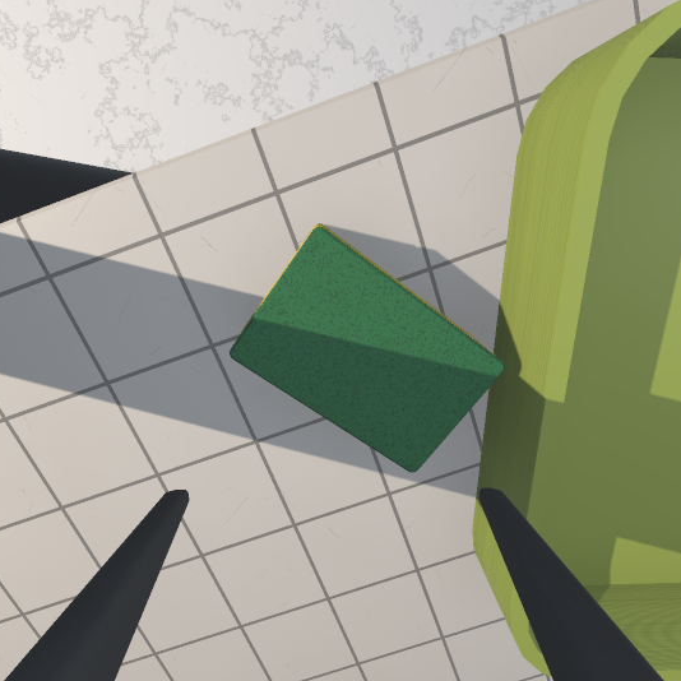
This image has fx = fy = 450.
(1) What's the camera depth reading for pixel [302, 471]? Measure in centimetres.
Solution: 23.3
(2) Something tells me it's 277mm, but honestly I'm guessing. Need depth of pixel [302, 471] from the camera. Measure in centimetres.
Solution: 23.3
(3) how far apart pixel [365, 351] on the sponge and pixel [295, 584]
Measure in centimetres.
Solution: 15.8
